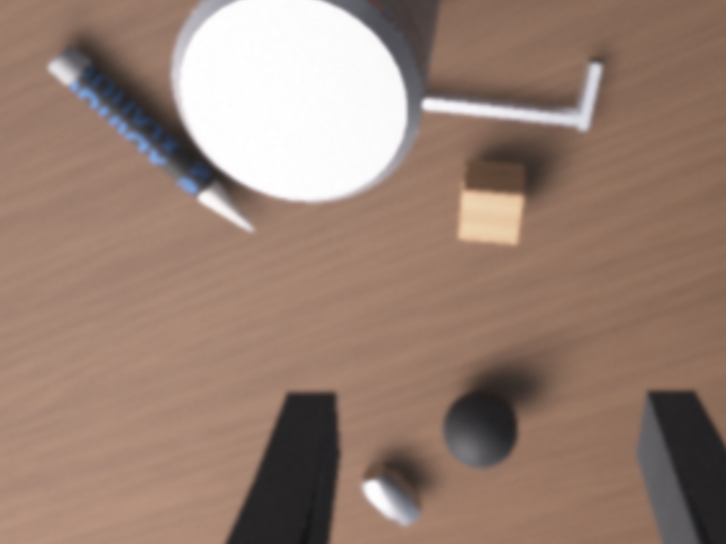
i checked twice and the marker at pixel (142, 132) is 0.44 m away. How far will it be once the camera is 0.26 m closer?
0.18 m
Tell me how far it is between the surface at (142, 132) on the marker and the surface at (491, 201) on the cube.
approximately 0.18 m
